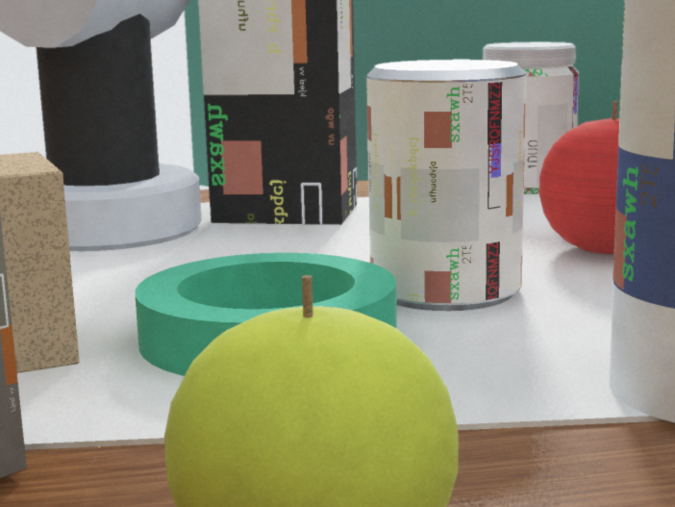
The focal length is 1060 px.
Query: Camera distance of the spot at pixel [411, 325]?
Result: 47.2 centimeters
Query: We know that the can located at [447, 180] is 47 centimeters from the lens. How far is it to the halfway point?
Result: 23.5 centimeters
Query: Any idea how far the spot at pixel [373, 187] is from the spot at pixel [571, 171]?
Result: 12.3 centimeters
